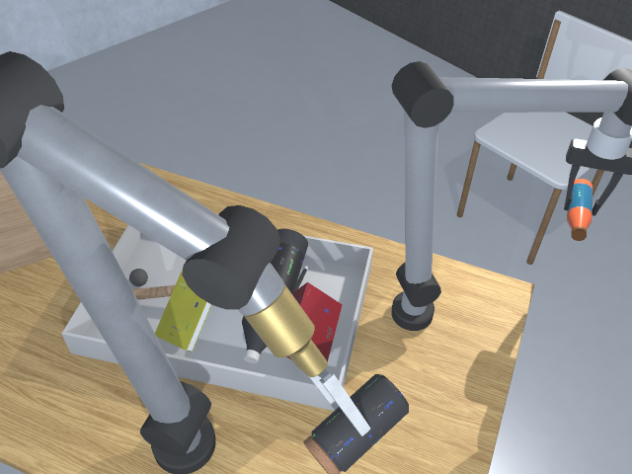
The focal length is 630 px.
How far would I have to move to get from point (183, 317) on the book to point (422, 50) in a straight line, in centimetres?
I'd say 297.9 cm.
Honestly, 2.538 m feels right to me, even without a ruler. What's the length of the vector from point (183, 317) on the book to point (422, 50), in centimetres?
Straight line: 297.9 cm.
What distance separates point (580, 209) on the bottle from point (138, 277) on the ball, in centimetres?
About 100.2 cm.
